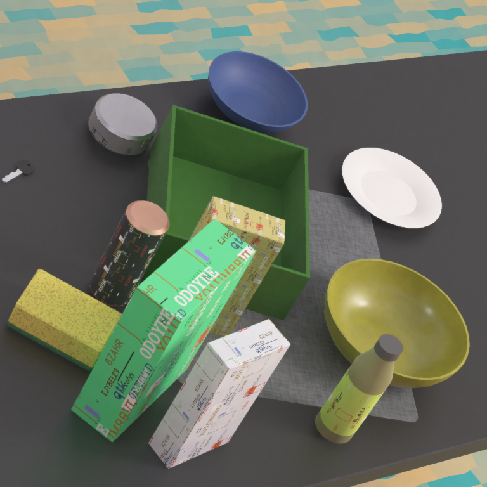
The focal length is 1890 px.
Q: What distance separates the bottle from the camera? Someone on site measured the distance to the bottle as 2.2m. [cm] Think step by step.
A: Depth ~ 220.0 cm, as given
So the depth is 220.0 cm.
